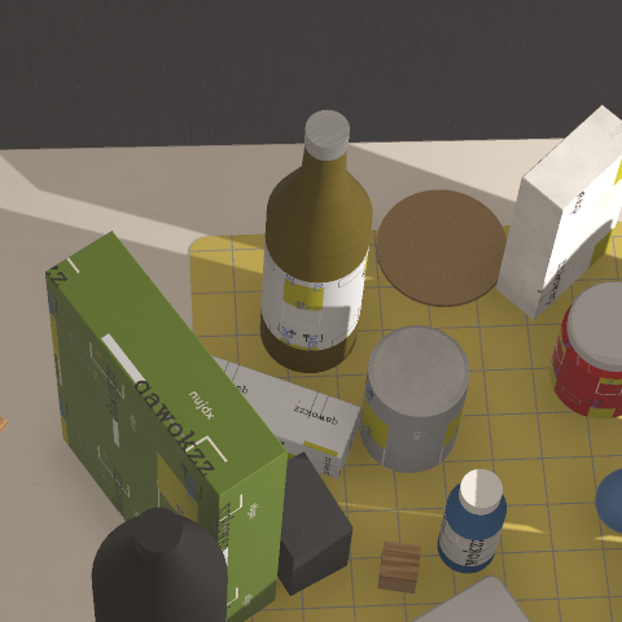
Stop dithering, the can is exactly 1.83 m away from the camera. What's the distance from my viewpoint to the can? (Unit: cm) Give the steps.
Depth: about 183.0 cm (given)
No estimate is needed, so the answer is 183.0 cm.
